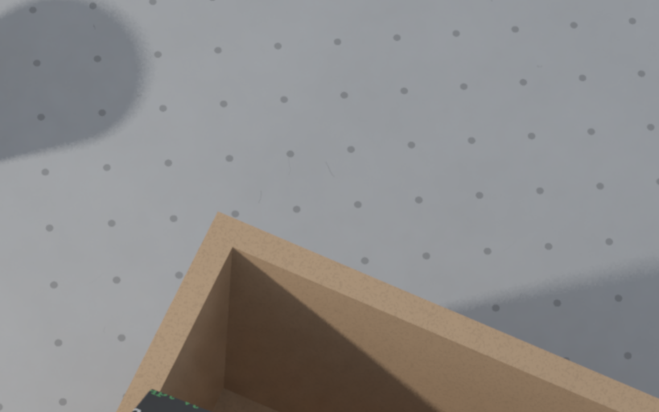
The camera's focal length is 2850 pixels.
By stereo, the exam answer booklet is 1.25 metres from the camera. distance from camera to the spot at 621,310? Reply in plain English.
The distance between the lens and the spot at 621,310 is 1.41 metres.
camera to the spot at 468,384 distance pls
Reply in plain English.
The spot at 468,384 has a depth from the camera of 1.24 metres.
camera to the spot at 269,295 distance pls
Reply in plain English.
The spot at 269,295 has a depth from the camera of 1.25 metres.
